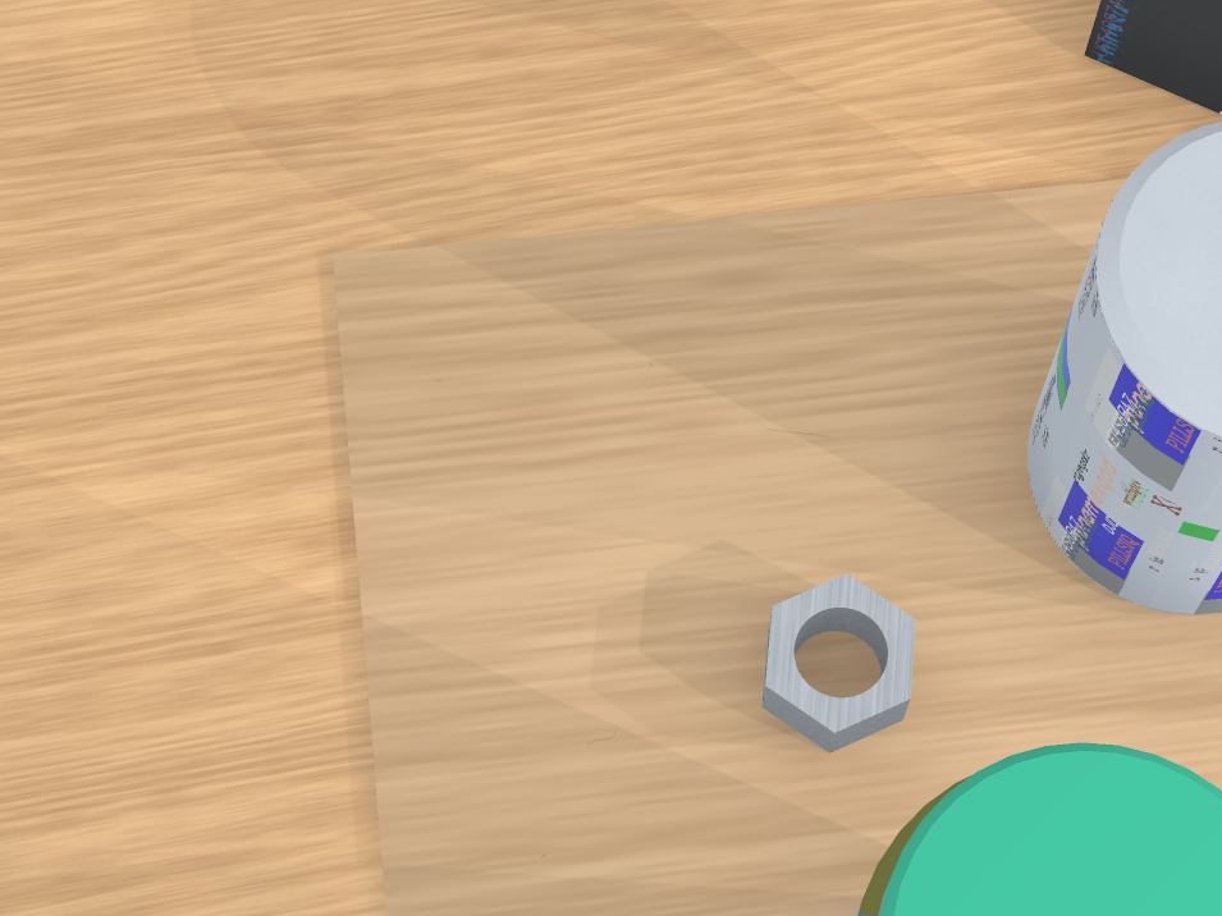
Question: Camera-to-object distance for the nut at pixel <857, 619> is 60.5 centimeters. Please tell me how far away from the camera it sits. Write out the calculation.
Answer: Distance from the camera ≈ 60.5 cm (given)
Answer: 60.5 cm
